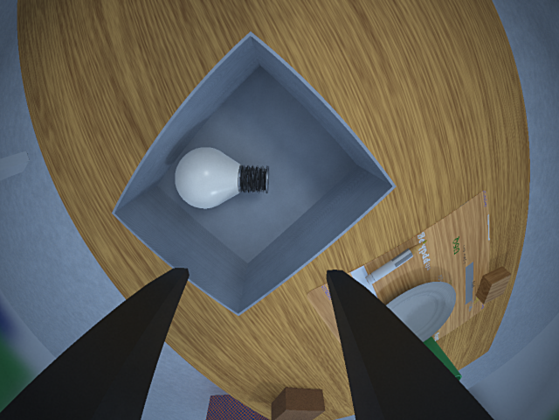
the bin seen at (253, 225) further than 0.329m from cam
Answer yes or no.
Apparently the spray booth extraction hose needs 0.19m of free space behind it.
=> no
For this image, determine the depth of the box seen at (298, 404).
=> 0.362m
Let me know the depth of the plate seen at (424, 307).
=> 0.311m
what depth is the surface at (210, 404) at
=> 1.588m
